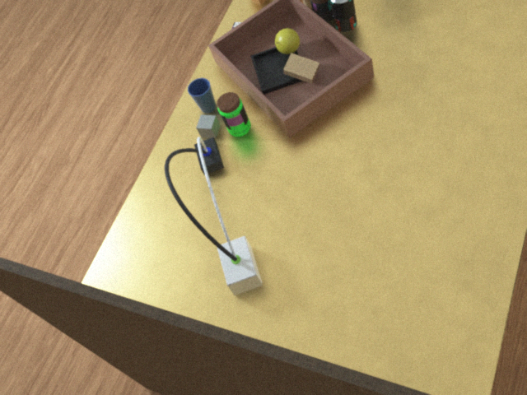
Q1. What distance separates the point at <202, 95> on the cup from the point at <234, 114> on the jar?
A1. 0.14 meters

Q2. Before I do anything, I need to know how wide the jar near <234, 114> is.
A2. 0.06 meters

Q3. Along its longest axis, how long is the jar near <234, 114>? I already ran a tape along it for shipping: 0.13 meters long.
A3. 0.13 meters

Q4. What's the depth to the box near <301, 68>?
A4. 1.84 meters

